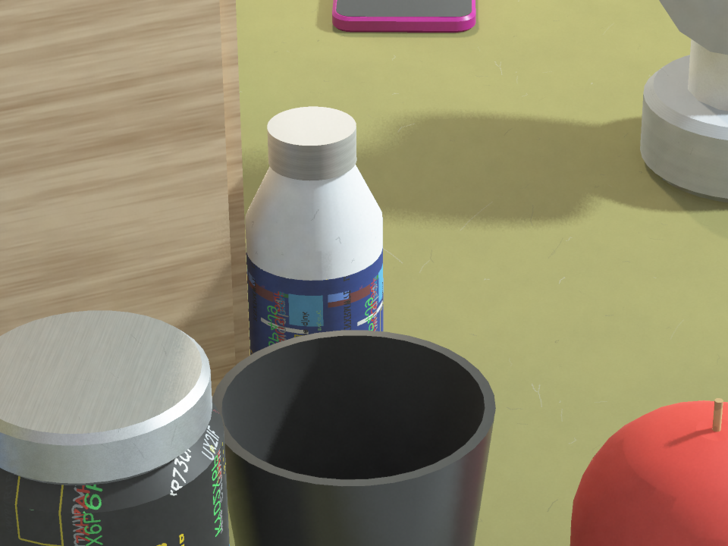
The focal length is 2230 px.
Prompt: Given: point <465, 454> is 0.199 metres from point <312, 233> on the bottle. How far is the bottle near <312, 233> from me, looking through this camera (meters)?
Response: 0.87 metres

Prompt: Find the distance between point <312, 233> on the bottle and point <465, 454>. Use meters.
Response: 0.199 metres

